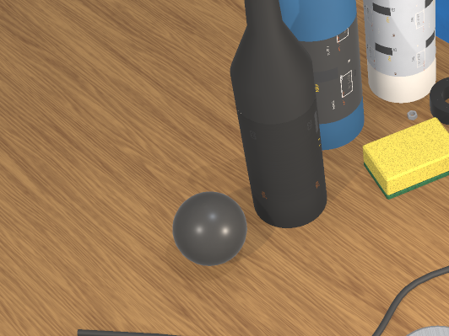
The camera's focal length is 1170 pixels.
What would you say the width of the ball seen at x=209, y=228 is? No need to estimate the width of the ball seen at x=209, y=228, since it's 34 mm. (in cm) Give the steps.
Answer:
True span = 3.4 cm, as given
So the width is 3.4 cm.
